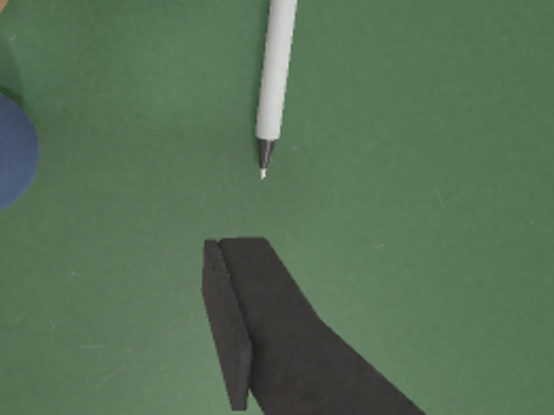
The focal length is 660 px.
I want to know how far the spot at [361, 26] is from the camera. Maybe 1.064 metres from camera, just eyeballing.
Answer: Looks like 0.215 metres.
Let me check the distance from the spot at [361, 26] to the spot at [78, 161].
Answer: Around 0.099 metres.
